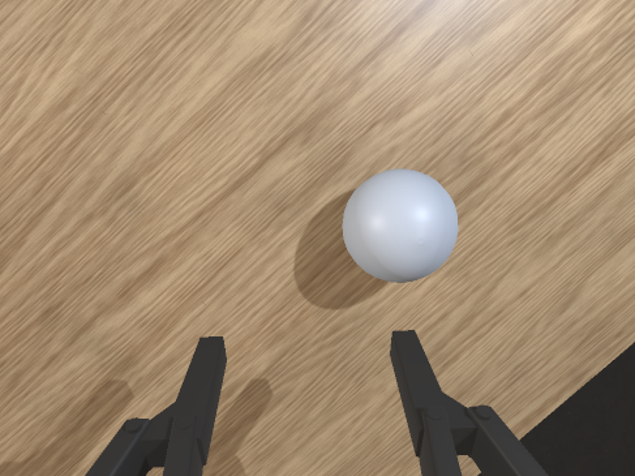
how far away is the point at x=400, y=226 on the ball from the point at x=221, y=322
The distance is about 0.12 metres.
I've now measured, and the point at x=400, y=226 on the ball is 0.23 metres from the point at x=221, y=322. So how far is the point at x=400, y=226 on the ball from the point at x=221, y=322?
According to the information above, 0.23 metres.
